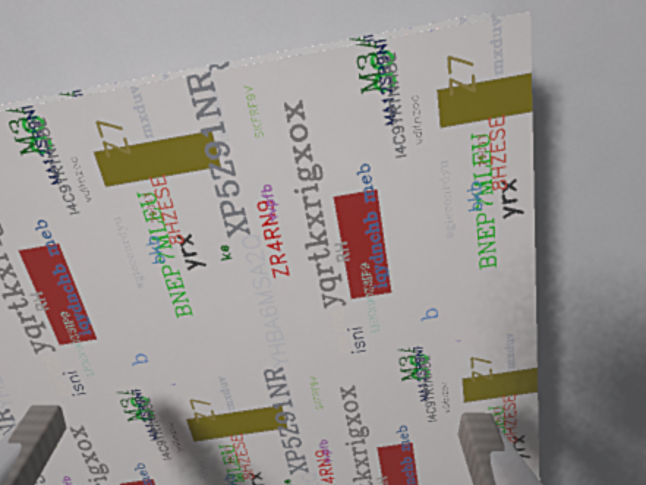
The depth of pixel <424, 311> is 0.132 metres.
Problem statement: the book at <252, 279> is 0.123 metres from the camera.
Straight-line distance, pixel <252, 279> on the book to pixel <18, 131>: 0.058 metres.
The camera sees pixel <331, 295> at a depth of 0.125 metres.
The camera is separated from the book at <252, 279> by 0.123 metres.
